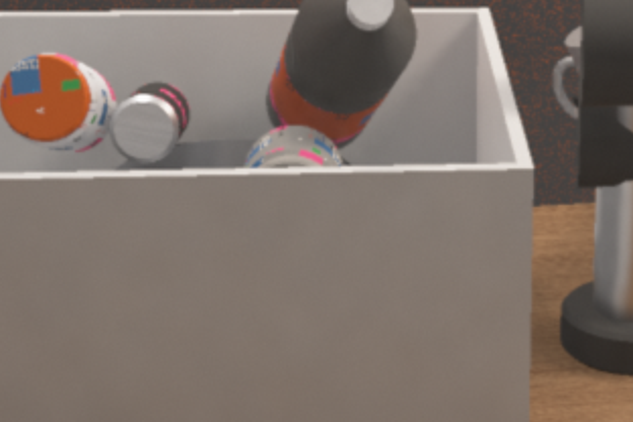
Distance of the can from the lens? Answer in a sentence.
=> In camera coordinates, the can has a depth of 1.4 m.
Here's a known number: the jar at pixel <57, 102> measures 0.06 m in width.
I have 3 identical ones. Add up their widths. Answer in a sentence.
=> That comes to 0.18 m.
